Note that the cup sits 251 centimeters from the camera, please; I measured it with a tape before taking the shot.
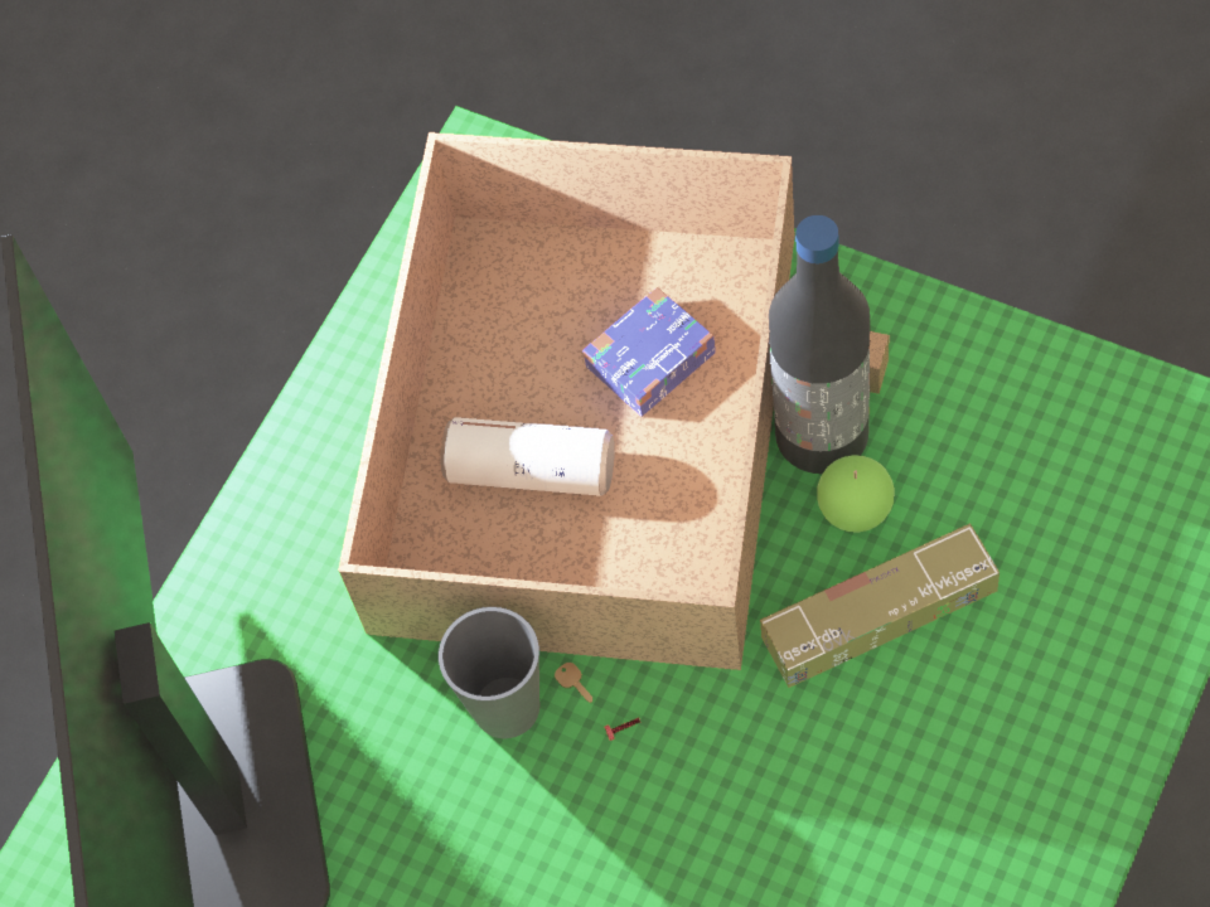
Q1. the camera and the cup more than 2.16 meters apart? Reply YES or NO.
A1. YES

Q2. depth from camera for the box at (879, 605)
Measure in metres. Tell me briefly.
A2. The camera is 2.48 meters from the box at (879, 605).

